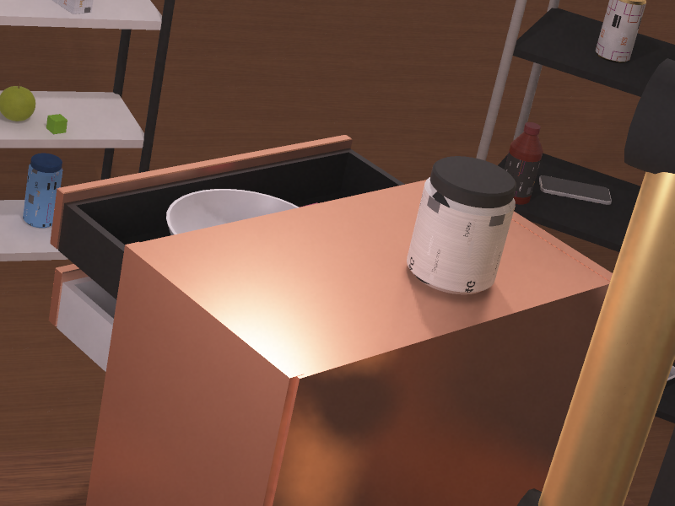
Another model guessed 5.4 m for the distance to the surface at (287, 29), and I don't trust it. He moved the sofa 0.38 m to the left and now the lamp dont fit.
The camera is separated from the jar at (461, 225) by 1.49 m.
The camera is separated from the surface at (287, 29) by 4.73 m.
